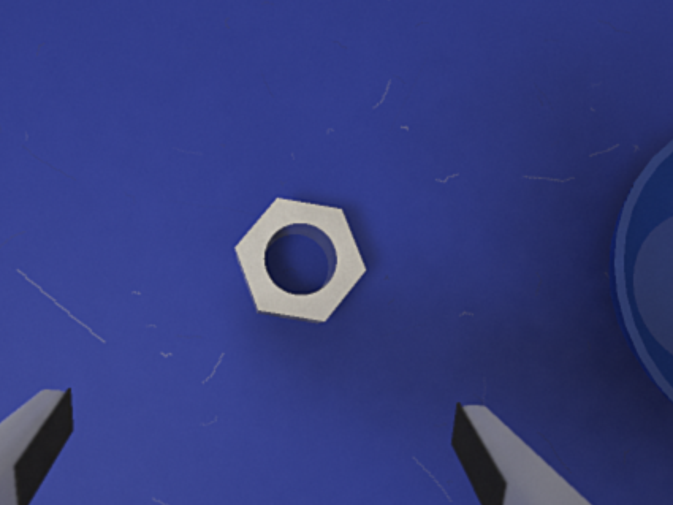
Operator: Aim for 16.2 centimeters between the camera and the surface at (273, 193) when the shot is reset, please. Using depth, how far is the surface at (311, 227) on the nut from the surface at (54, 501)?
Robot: Approx. 12.7 centimeters
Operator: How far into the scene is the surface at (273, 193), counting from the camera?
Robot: Approx. 21.6 centimeters
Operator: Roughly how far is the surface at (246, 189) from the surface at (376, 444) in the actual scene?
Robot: Approx. 10.4 centimeters
